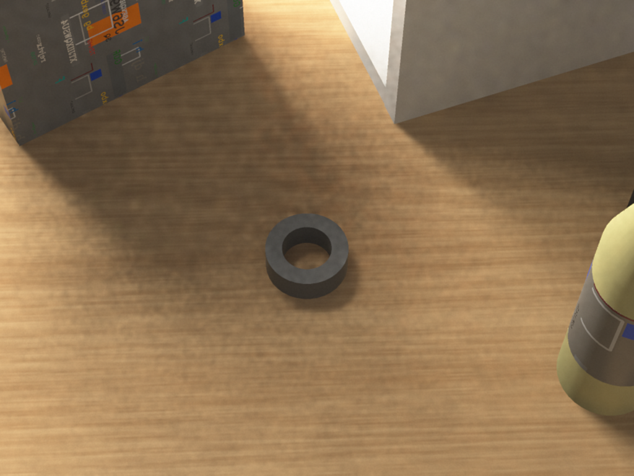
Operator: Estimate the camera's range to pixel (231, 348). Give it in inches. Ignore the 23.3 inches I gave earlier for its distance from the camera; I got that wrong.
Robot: ~30.8 inches
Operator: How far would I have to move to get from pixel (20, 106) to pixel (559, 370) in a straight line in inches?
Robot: ~15.4 inches
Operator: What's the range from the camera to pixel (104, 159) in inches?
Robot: ~33.9 inches
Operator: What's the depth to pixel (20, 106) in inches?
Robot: ~33 inches
